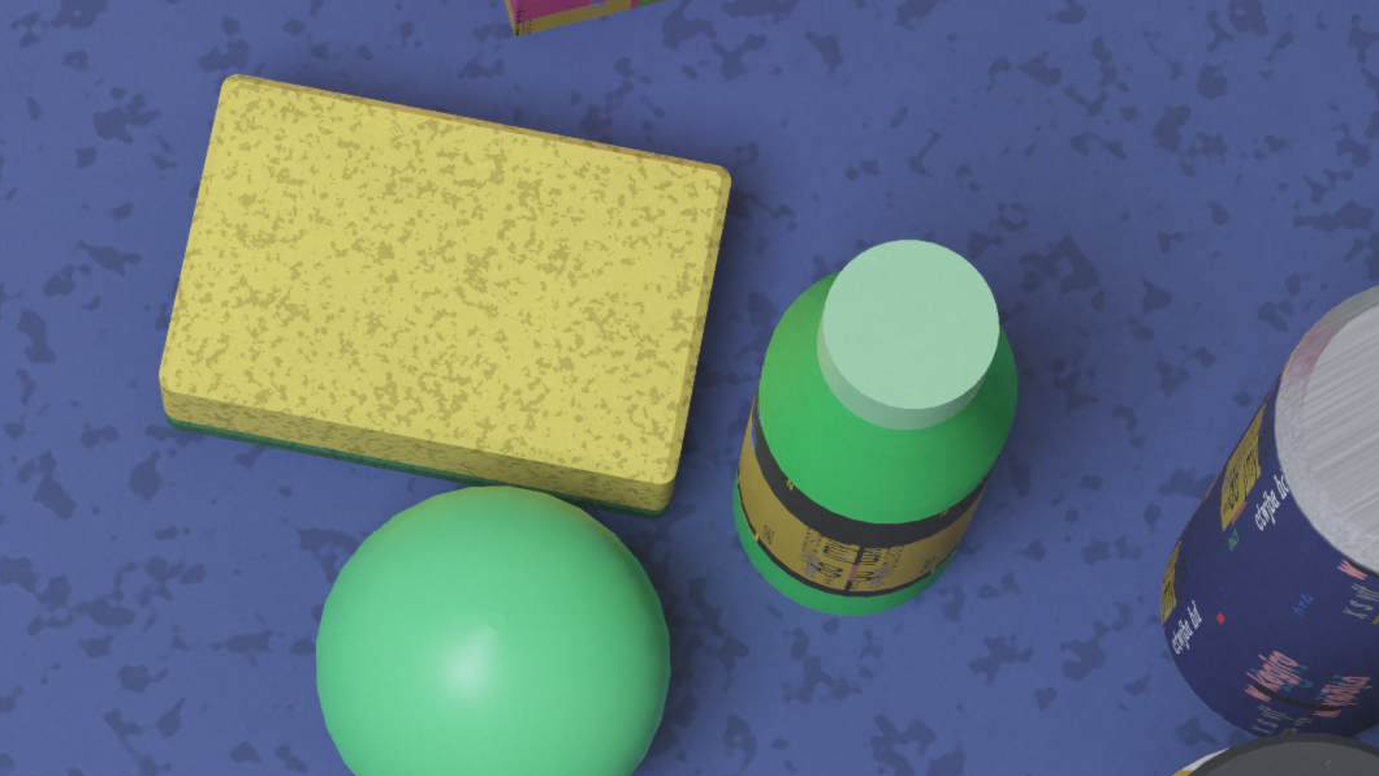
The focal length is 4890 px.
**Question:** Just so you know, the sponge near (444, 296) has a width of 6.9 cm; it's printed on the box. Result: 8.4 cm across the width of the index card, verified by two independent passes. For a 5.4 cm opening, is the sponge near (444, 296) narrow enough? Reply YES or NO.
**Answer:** NO

